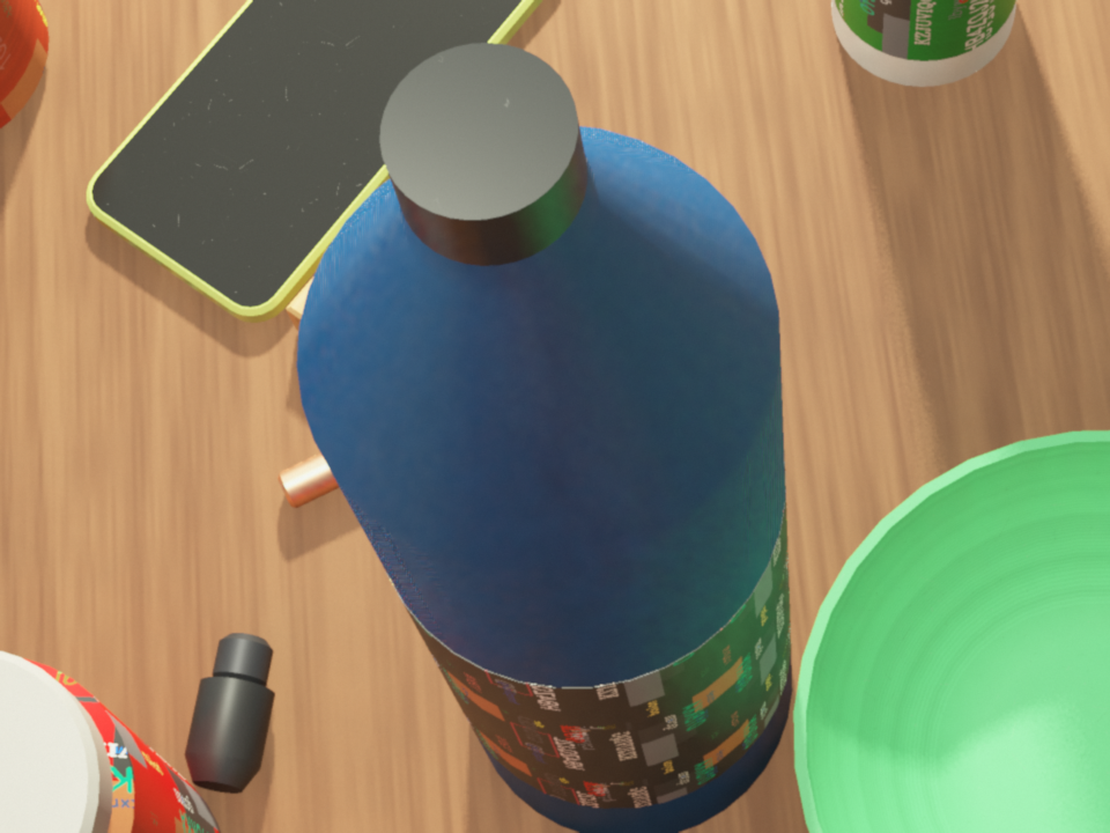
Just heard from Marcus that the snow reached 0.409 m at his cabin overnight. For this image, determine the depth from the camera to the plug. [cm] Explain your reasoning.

Real size ~ 2.1 cm
Opposite edges: (194, 705), (270, 720)
Size in the image = sqrt((270 - 194)**2 + (720 - 705)**2) = 77 px
Focal length ~ 2350 px
Distance from the camera = focal length * real size / size in the image = 2350 * 2.1 / 77 = 64.1 cm
